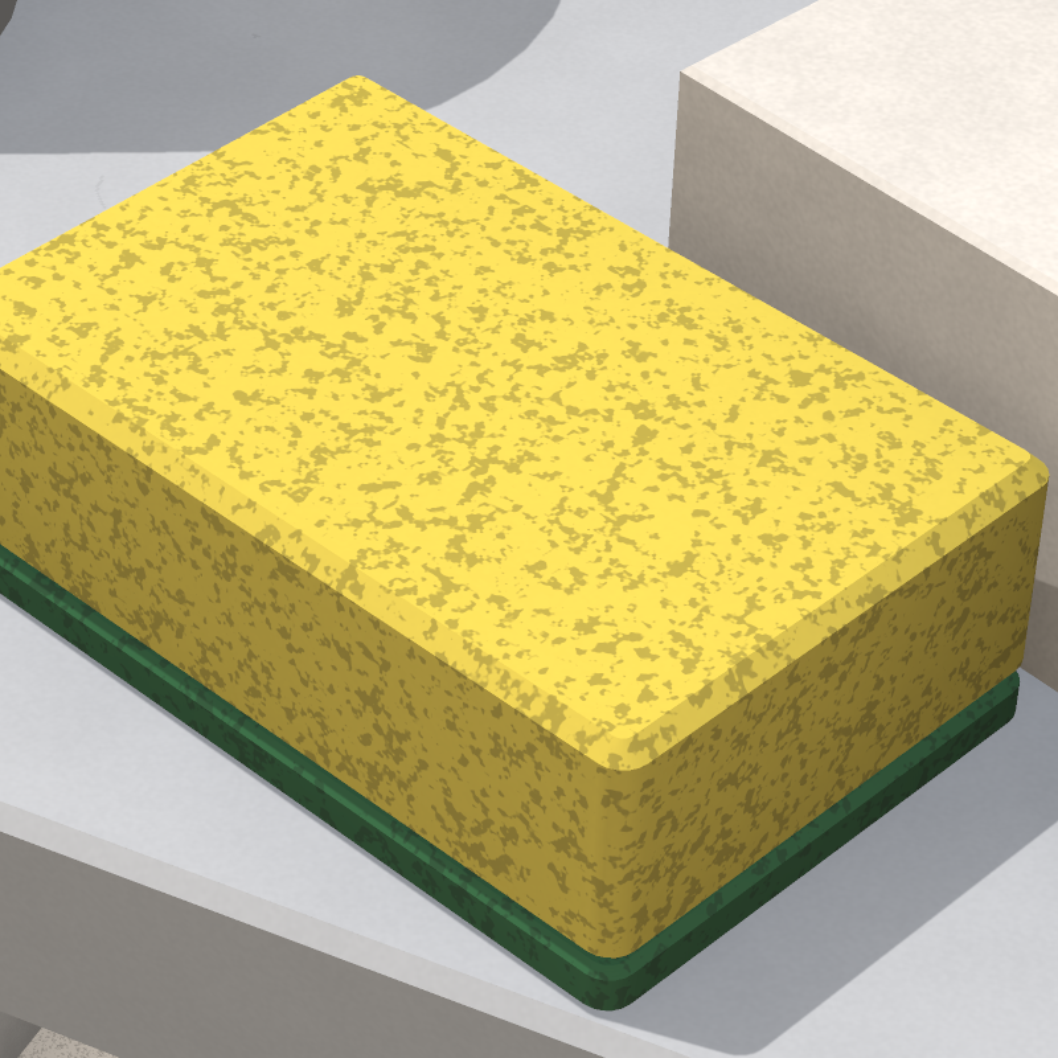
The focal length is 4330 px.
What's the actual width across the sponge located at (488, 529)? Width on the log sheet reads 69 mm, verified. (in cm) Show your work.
Physical size = 6.9 cm (as stated)
There's nothing to calculate: the width is 6.9 cm.
